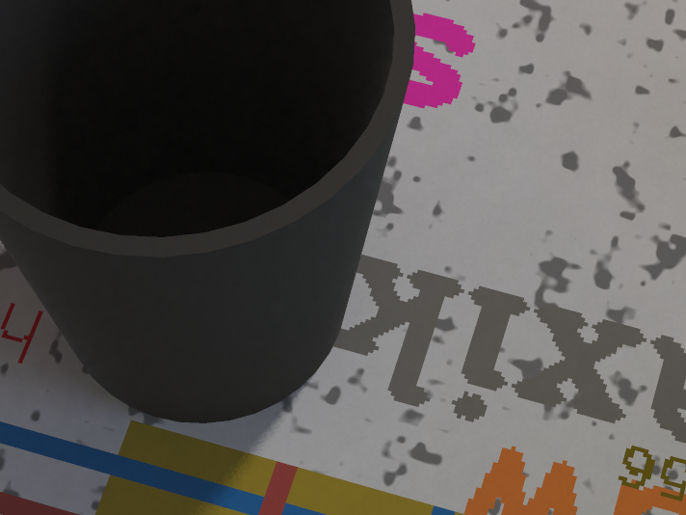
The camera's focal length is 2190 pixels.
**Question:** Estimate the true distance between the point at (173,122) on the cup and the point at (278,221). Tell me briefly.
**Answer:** Around 85 millimetres.

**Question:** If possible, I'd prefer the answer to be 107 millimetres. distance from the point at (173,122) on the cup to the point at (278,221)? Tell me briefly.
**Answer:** Close to 85 millimetres.

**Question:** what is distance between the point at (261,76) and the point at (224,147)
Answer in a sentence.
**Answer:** That's roughly 23 millimetres.

